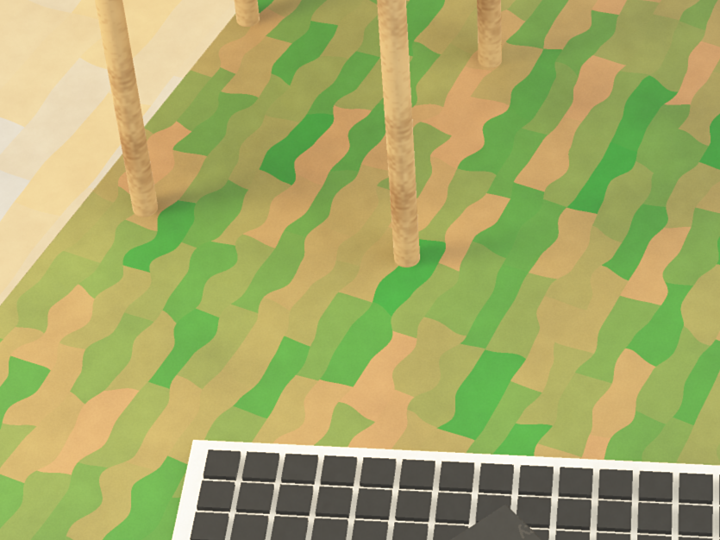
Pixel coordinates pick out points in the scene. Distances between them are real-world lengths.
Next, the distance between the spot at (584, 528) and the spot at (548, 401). 0.094 m
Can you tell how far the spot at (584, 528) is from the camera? 1.044 m
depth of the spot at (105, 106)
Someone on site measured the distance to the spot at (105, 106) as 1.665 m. 1.665 m
